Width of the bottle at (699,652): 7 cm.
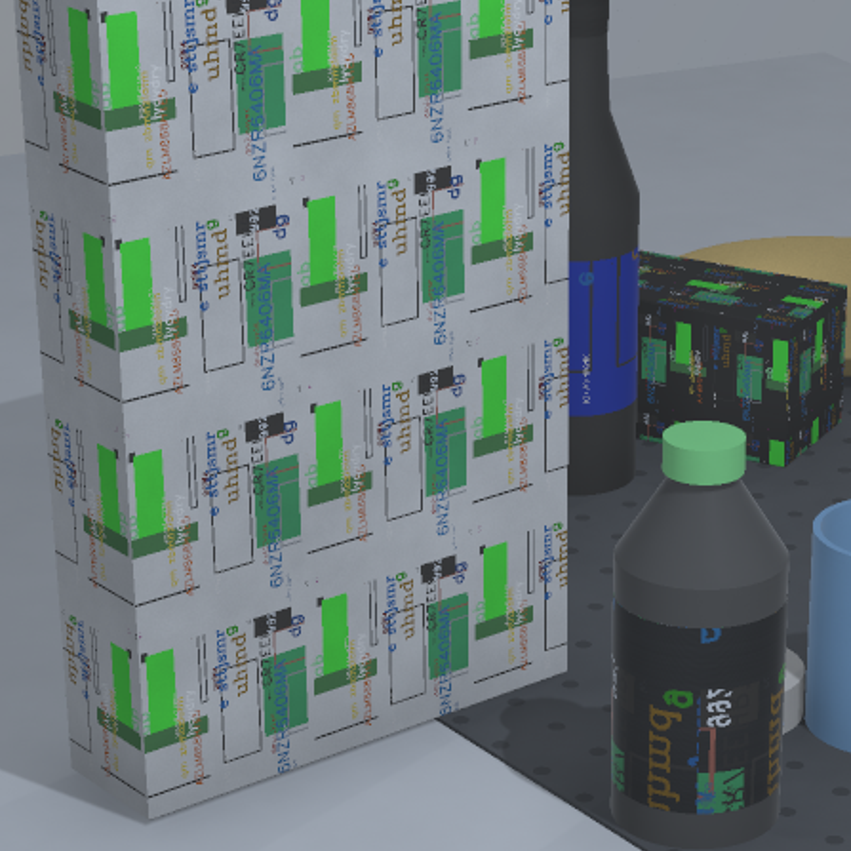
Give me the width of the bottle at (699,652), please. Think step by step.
Actual size = 7.0 cm (as stated)
No estimate is needed, so the answer is 7.0 cm.
